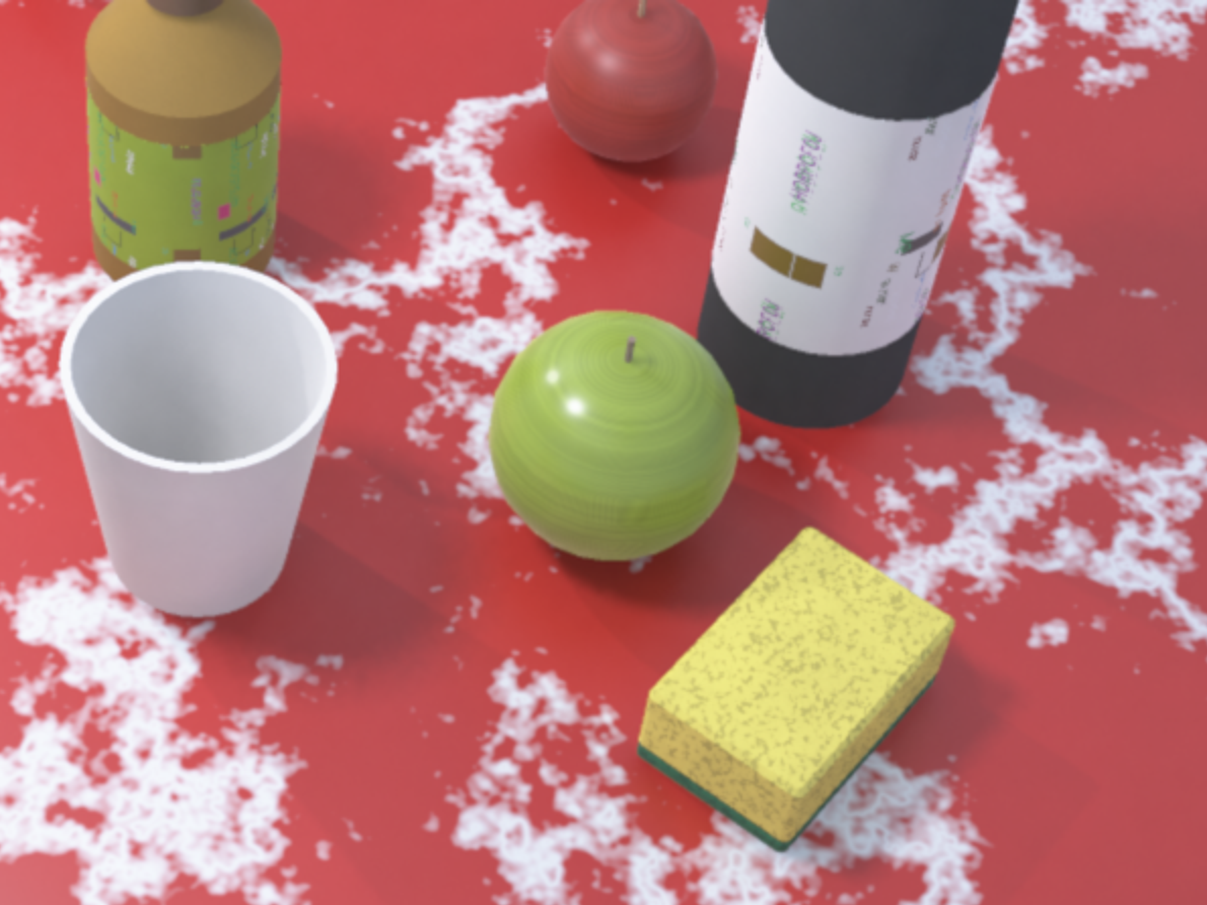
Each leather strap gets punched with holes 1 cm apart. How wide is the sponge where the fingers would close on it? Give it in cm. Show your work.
Depth ~ 92.2 cm
Edges: (718, 619), (871, 753)
Size in the image = sqrt((871 - 718)**2 + (753 - 619)**2) = 203 px
Focal length ~ 2900 px
Physical size = depth * size in the image / focal length = 92.2 * 203 / 2900 = 6.5 cm
